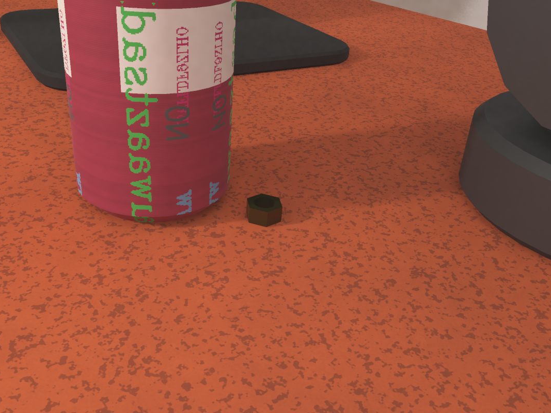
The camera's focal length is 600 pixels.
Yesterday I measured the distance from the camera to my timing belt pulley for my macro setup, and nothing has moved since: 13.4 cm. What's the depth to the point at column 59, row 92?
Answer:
About 33.8 cm
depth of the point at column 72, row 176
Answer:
About 25.3 cm
